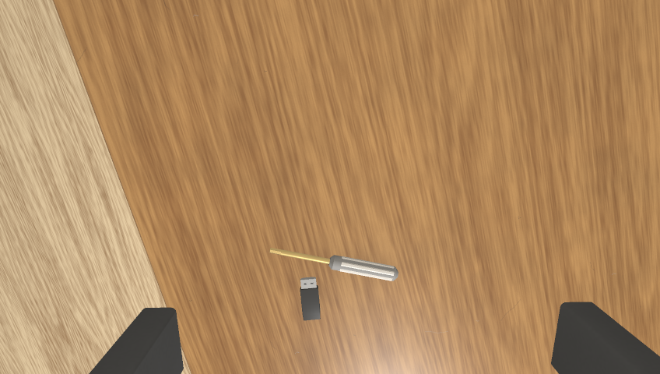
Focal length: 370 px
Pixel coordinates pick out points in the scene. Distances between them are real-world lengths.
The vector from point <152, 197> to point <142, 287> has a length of 98.9 cm.
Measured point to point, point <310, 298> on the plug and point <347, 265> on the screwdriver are 4.8 cm apart.
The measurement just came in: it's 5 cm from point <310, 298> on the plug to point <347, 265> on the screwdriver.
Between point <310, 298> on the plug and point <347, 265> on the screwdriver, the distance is 5 cm.
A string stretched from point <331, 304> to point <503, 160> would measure 20.9 cm.
